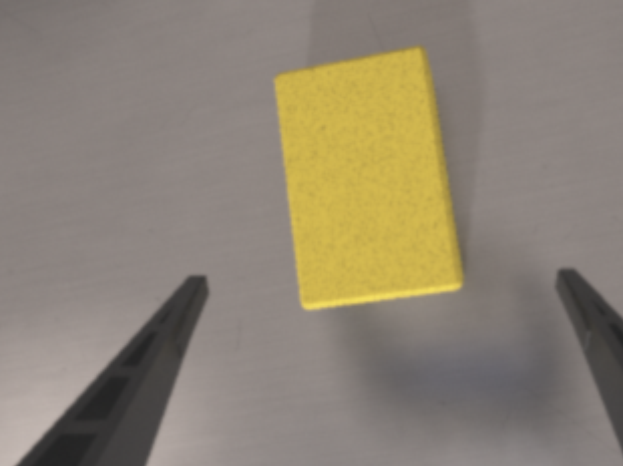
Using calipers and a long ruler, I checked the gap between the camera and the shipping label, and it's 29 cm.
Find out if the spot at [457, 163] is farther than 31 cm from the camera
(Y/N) N.
